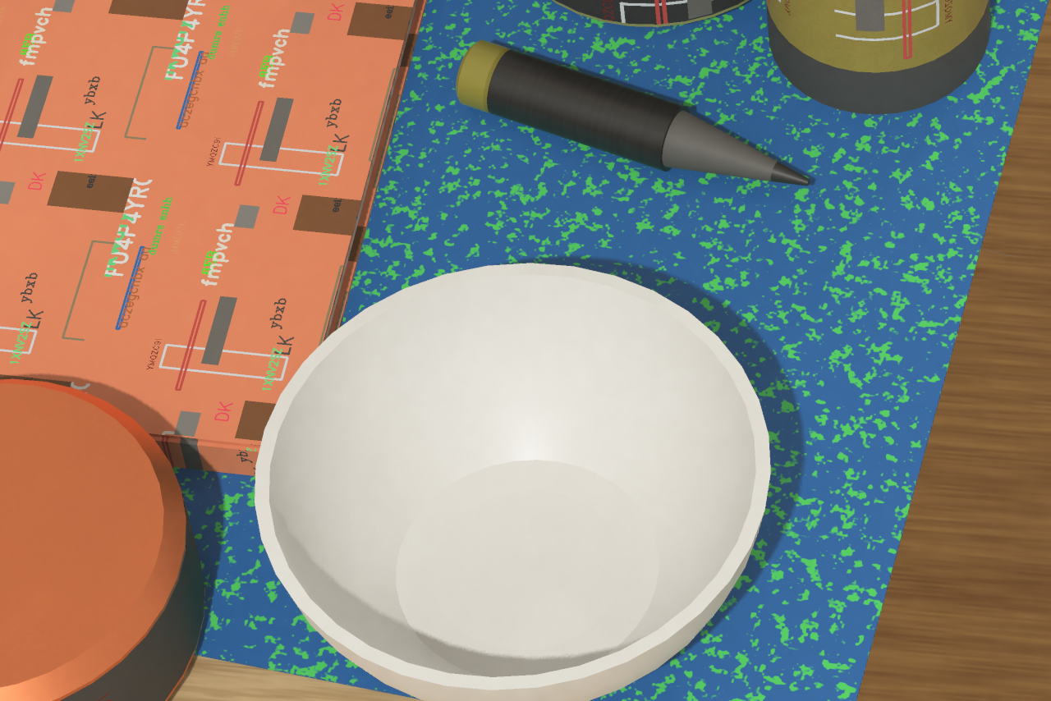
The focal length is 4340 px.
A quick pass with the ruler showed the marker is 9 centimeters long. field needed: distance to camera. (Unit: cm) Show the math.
Physical span = 9.0 cm (from the question)
Endpoints: (460, 67), (809, 183)
Apparent span = sqrt((809 - 460)^2 + (183 - 67)^2) = 368 px
Depth = focal length * physical span / apparent span = 4340 * 9.0 / 368 = 106.1 cm
